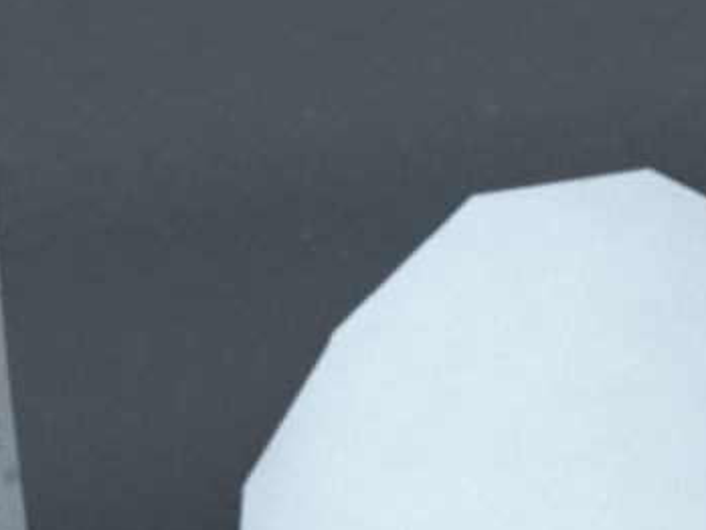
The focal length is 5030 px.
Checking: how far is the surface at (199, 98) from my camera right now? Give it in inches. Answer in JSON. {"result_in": 20.8}
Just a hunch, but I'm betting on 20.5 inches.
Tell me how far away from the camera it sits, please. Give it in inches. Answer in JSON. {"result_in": 20.8}
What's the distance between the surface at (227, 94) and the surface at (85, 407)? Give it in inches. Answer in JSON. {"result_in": 1.4}
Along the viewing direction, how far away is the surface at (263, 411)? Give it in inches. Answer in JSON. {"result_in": 20.8}
